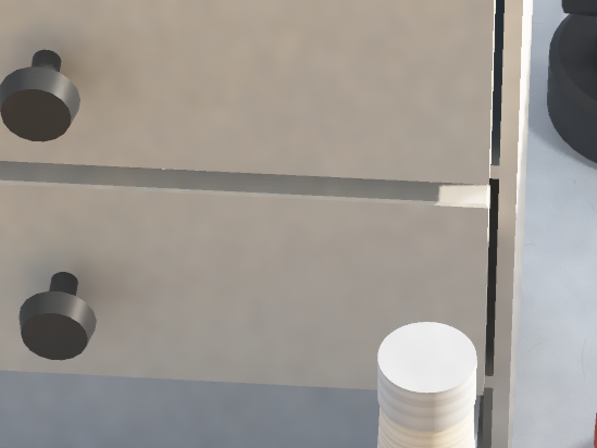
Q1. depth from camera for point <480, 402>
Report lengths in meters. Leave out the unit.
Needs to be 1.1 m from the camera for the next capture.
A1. 1.45

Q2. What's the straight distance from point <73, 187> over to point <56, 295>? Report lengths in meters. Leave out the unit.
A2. 0.04

